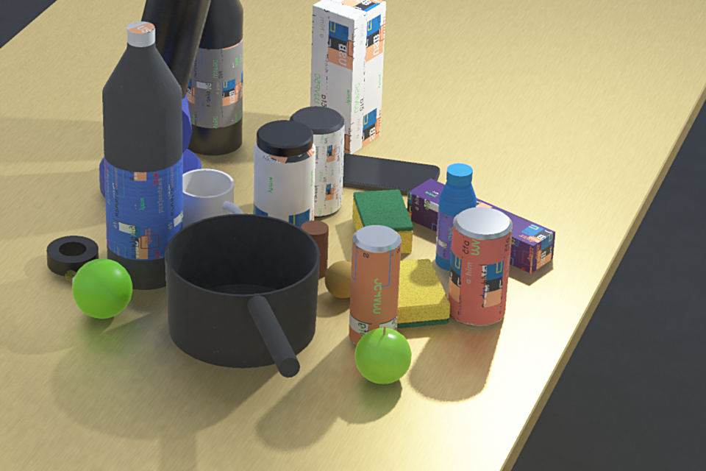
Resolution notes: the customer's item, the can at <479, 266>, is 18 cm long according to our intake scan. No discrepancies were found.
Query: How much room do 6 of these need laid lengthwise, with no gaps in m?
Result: 1.08 m.
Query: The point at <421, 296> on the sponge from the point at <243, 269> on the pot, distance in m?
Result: 0.28 m.
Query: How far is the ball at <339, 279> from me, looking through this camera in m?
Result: 3.36 m.
